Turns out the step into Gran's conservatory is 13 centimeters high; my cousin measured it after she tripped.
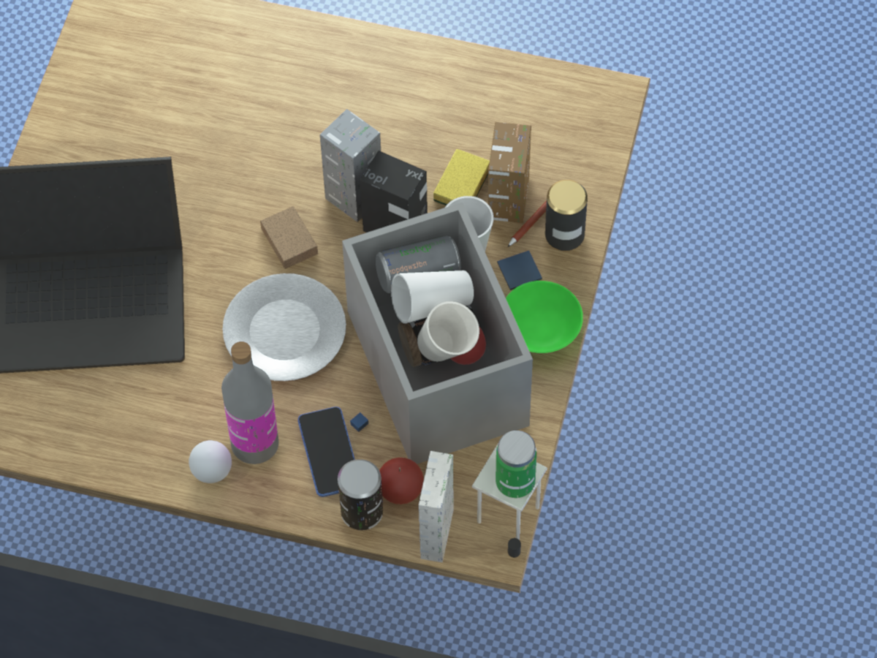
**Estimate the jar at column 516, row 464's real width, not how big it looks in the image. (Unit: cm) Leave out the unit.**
6

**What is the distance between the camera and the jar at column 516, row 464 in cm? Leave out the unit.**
389

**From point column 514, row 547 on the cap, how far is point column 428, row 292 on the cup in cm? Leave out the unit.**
41

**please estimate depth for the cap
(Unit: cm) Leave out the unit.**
407

